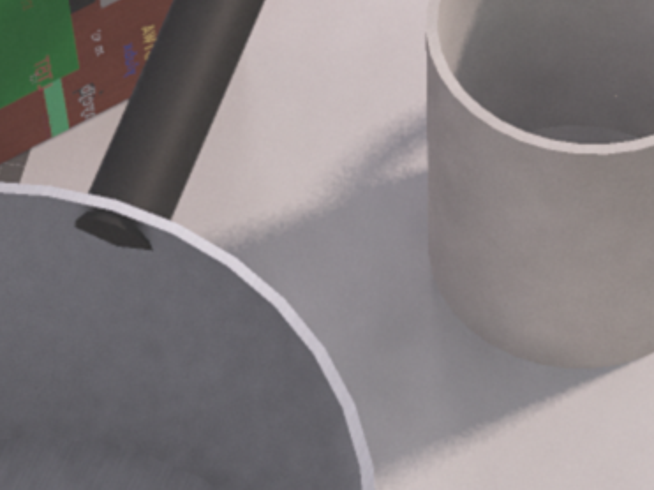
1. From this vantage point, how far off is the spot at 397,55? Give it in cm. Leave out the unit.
92.2
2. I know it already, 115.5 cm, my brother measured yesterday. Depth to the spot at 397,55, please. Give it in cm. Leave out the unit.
115.5
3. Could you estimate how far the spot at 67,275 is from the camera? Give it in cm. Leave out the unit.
97.4
